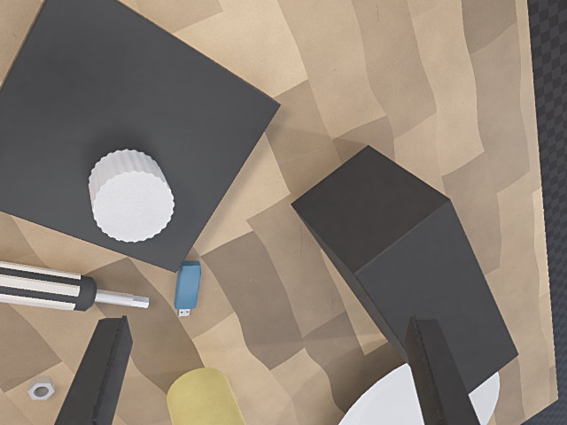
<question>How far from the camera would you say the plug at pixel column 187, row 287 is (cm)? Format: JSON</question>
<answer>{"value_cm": 32}</answer>
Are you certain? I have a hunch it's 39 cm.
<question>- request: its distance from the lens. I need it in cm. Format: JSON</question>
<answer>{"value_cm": 32}</answer>
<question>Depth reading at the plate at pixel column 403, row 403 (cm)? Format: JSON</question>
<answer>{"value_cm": 47}</answer>
